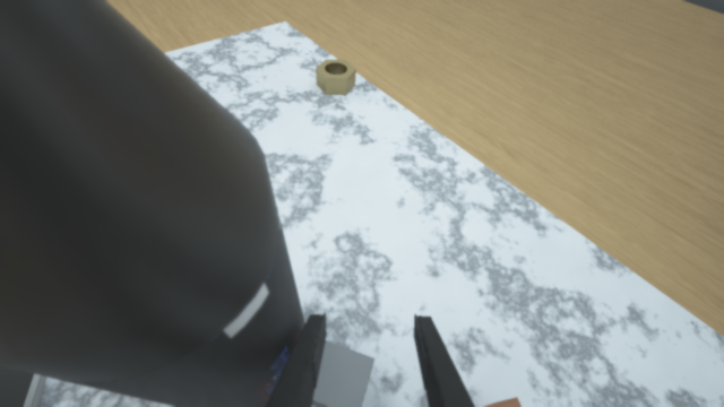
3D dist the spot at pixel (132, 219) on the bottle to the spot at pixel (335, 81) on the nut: 31.7 centimetres
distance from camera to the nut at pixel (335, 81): 33.5 centimetres
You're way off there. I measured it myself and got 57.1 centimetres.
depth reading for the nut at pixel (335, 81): 57.1 centimetres
